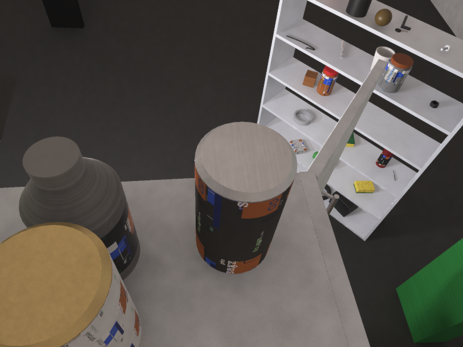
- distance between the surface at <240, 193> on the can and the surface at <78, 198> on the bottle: 96 millimetres
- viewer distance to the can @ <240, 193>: 206 millimetres
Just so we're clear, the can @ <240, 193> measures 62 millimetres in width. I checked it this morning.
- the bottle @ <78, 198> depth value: 210 millimetres
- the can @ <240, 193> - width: 62 millimetres
